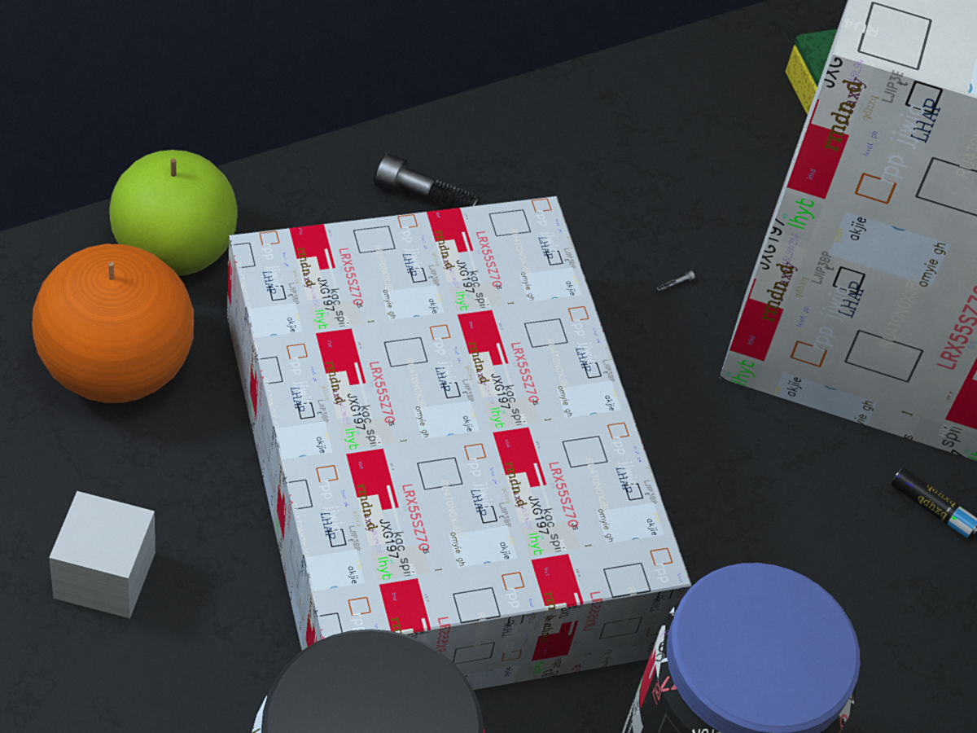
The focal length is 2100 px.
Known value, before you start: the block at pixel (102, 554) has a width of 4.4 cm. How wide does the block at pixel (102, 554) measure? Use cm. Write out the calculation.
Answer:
True size ≈ 4.4 cm (your figure)
No estimate is needed, so the answer is 4.4 cm.
